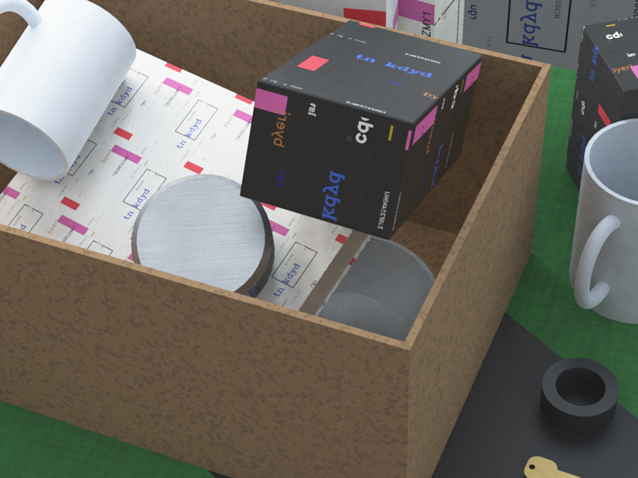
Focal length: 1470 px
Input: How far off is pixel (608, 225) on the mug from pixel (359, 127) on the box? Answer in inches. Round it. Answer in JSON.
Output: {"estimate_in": 9}
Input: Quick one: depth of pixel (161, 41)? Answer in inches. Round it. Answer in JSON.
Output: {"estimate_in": 42}
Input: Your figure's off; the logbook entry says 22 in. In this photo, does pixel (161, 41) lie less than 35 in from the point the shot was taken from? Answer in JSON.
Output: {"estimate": true}
